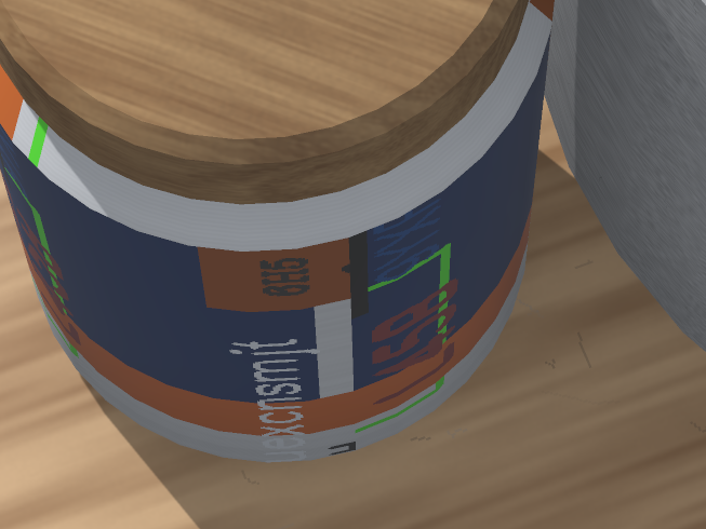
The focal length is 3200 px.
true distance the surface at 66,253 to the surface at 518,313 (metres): 0.082
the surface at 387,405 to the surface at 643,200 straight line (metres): 0.042
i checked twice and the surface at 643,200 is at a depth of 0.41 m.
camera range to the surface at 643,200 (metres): 0.41
